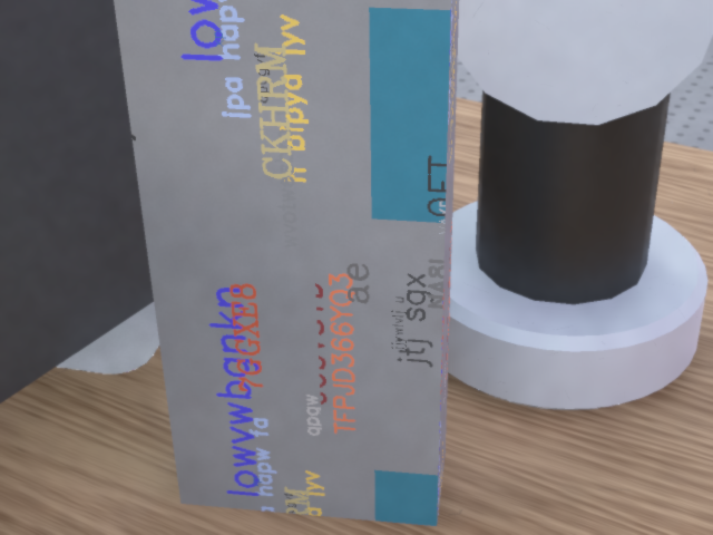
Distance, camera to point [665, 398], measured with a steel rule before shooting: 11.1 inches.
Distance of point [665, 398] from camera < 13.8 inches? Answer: Yes
